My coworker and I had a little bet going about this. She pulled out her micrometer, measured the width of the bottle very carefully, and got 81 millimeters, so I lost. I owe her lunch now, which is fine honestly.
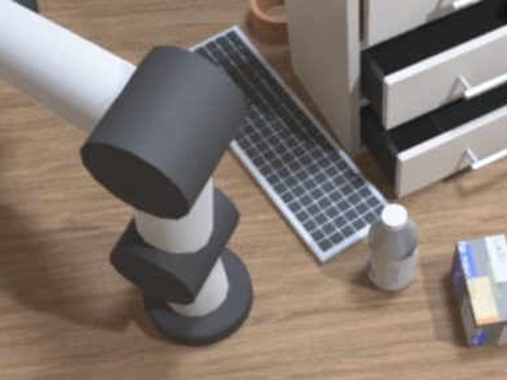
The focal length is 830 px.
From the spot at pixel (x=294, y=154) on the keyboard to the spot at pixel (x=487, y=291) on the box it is 498 millimeters.
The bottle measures 81 millimeters across.
